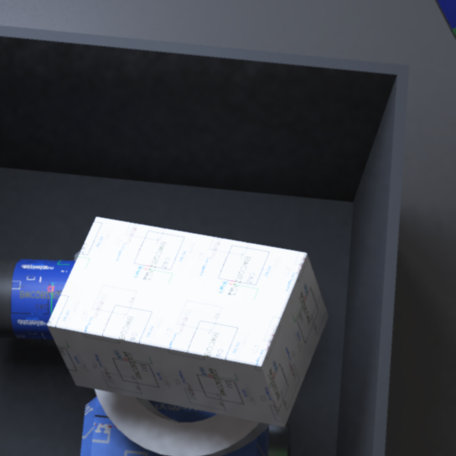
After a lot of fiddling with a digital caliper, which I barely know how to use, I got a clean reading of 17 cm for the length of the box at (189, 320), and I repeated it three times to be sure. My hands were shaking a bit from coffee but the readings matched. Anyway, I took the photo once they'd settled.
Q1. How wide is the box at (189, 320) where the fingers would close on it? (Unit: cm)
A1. roughly 11 cm

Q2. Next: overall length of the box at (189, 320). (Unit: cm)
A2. 17 cm

